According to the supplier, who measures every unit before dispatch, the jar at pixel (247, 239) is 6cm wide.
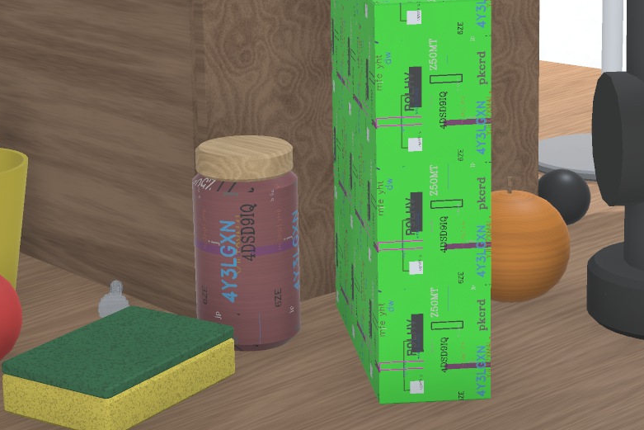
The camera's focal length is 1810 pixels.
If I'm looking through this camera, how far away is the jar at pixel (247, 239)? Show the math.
Physical span = 6.0 cm (from the question)
Edges: (194, 245), (298, 241)
Span in pixels = sqrt((298 - 194)^2 + (245 - 241)^2) = 104 px
Depth = focal length * physical span / span in pixels = 1810 * 6.0 / 104 = 104.4 cm
